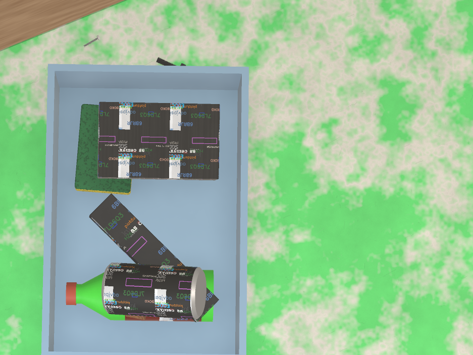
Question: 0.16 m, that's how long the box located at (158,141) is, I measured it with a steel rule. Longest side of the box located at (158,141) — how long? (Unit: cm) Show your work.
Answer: Actual size ≈ 16.0 cm (as stated)
There's nothing to calculate: the length is 16.0 cm.
